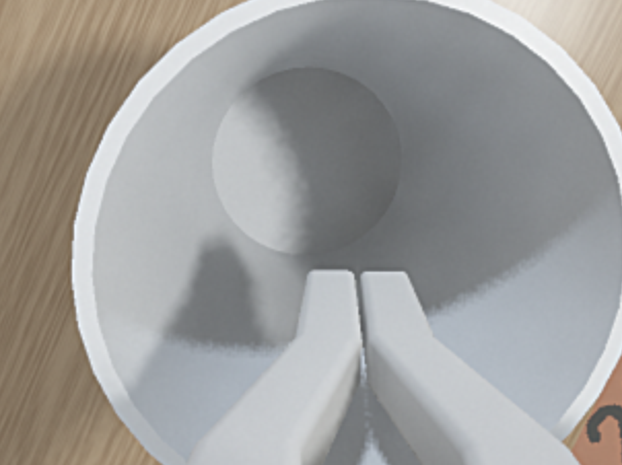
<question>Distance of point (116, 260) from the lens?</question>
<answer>11.6 centimetres.</answer>
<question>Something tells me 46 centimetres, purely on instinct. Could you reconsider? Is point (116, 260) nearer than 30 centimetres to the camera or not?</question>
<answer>Yes.</answer>
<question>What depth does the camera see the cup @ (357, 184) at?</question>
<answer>20.9 centimetres.</answer>
